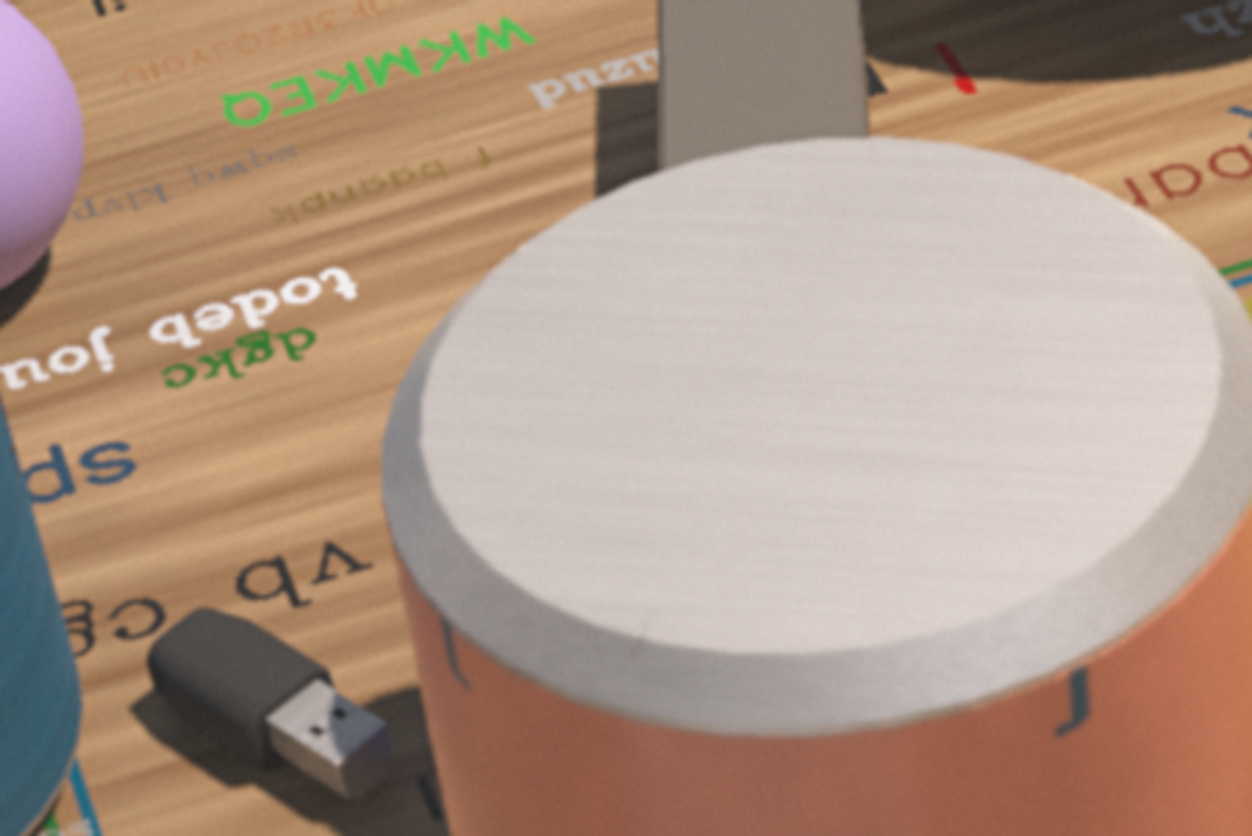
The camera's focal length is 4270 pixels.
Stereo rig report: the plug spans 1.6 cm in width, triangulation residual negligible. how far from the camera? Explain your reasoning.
Actual size ≈ 1.6 cm (given)
Edges: (239, 757), (305, 654)
Size in pixels = sqrt((305 - 239)^2 + (757 - 654)^2) = 122 px
Distance from the camera = focal length * actual size / size in pixels = 4270 * 1.6 / 122 = 56.0 cm
